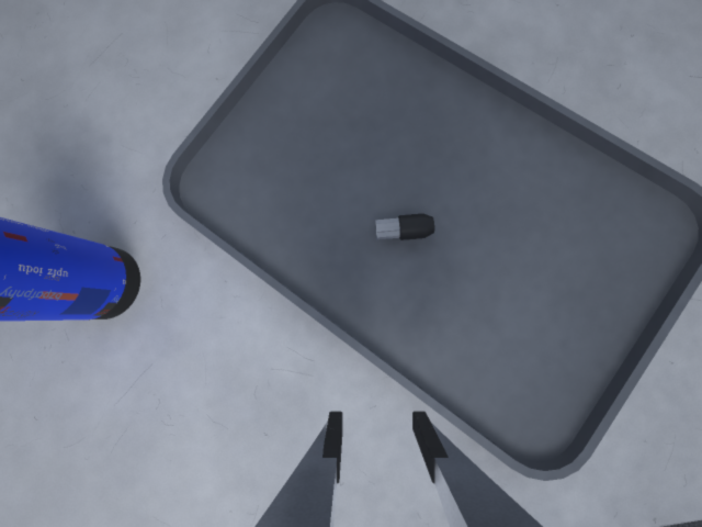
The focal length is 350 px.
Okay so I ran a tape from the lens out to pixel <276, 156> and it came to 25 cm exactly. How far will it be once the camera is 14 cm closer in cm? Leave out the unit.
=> 11
